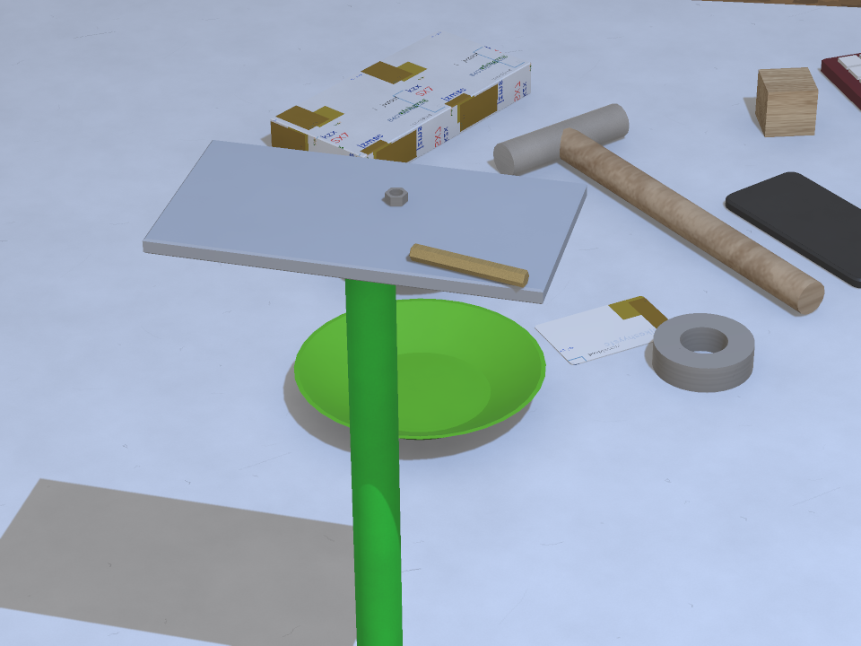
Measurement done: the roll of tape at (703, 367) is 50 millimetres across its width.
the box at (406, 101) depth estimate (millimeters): 1434
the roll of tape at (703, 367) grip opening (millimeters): 50
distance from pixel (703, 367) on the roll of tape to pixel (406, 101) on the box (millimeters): 311
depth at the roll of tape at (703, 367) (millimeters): 1208
